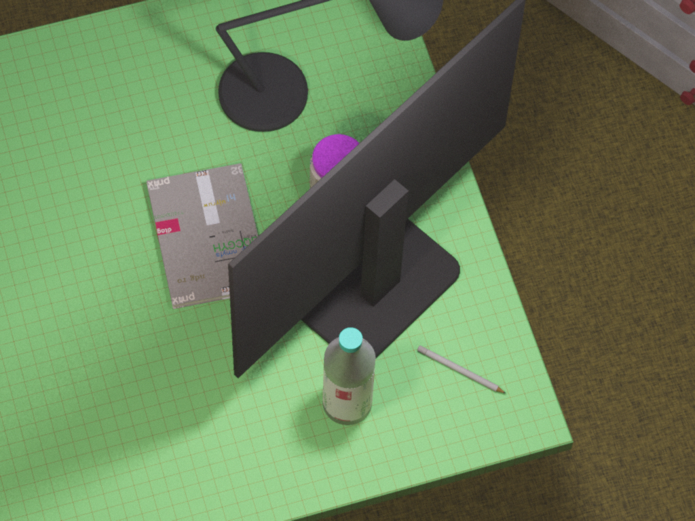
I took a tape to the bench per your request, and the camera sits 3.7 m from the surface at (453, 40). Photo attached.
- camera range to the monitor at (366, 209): 2.6 m.
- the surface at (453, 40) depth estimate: 3.7 m.
